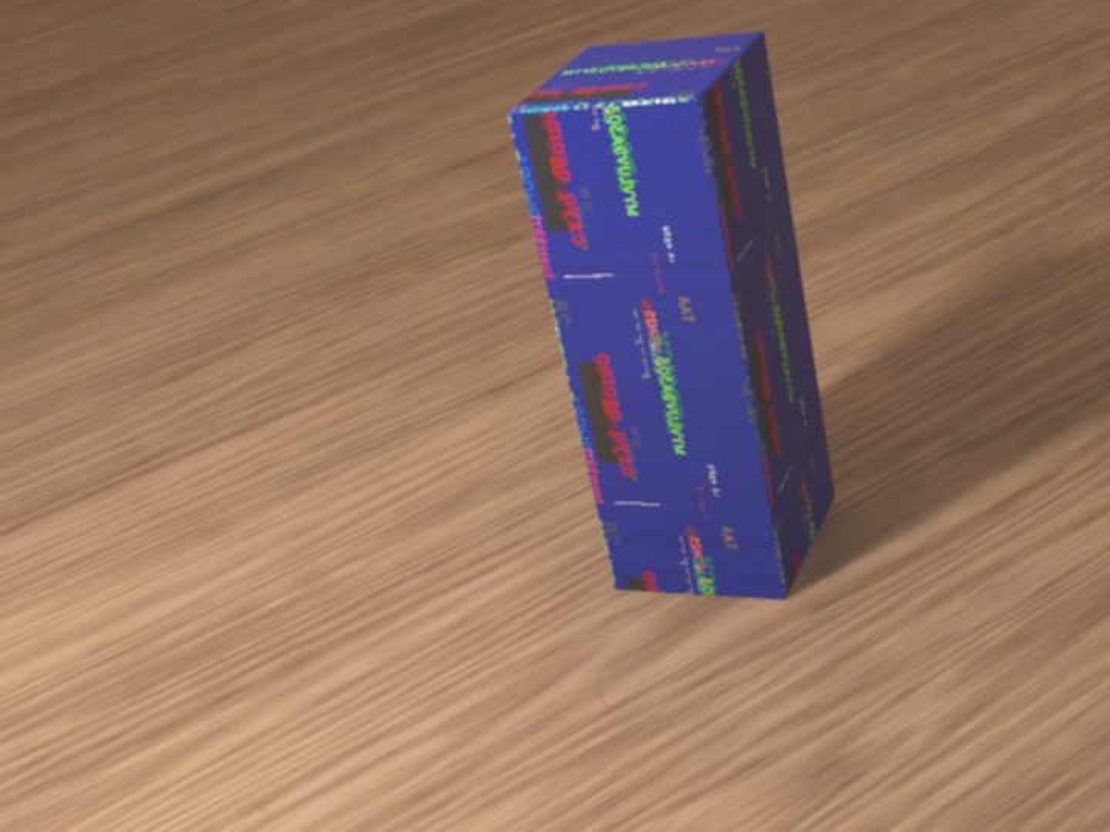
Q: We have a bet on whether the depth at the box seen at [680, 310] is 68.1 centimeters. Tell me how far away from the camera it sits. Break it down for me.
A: Real size ≈ 20.4 cm
Edge pixels: (631, 43), (716, 594)
Size in pixels = √((716 − 631)² + (594 − 43)²) = 558 px
Focal length ≈ 1650 px
Distance = focal length × real size ÷ size in pixels = 1650 × 20.4 ÷ 558 = 60.3 cm
